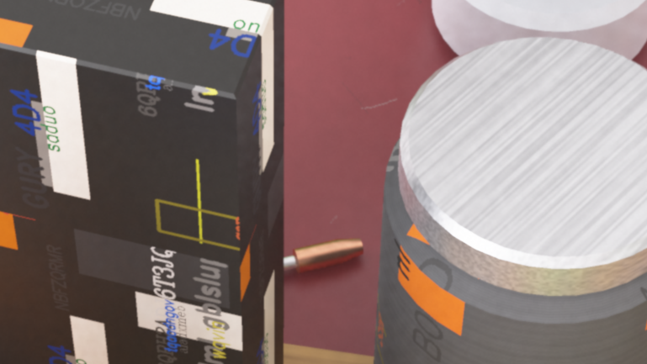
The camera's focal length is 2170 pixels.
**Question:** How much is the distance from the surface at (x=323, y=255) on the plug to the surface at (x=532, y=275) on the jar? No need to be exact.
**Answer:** About 15 cm.

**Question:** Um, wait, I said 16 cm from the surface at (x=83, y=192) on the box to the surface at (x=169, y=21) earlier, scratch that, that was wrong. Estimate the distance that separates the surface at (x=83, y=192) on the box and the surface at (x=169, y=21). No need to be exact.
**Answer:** About 5 cm.

